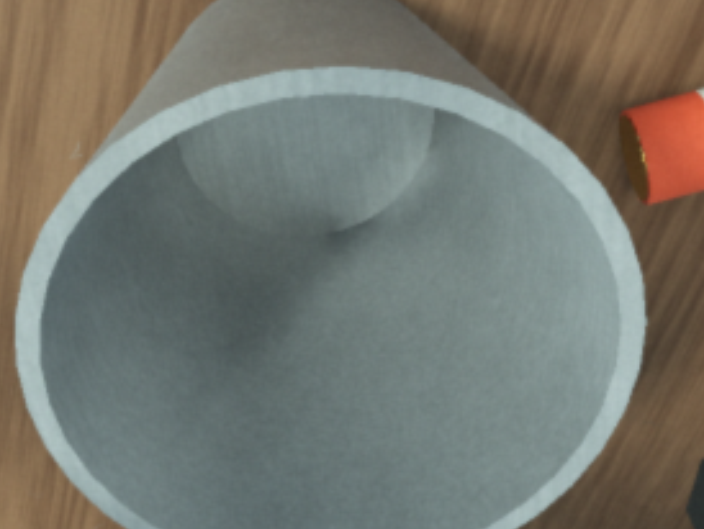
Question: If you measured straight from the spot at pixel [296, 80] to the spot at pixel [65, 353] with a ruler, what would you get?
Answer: 52 mm

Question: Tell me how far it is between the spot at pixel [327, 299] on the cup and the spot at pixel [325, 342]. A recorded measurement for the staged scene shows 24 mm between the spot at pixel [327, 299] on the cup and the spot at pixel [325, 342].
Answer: 24 mm

